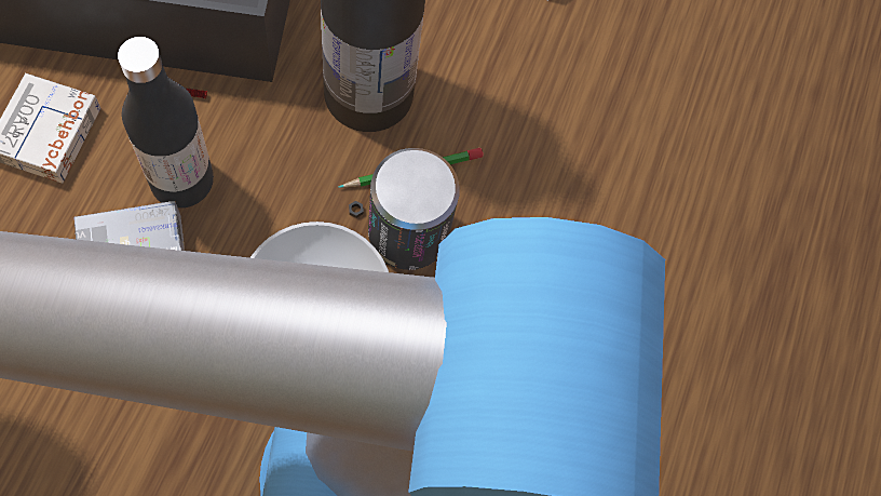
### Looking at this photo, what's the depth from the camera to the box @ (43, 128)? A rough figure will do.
around 99 cm

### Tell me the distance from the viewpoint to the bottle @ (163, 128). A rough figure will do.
around 85 cm

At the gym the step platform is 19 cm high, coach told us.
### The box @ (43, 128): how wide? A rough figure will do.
around 8 cm

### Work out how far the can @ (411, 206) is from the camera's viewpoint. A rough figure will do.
around 87 cm

